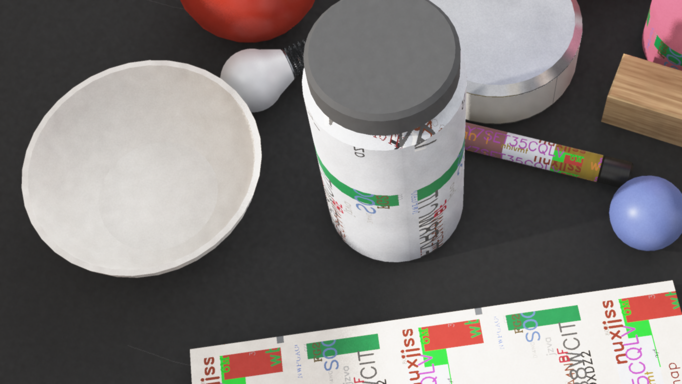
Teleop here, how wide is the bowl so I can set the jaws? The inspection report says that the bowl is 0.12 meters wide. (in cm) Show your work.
Physical size ≈ 12.0 cm (from the question)
So the width is 12.0 cm.
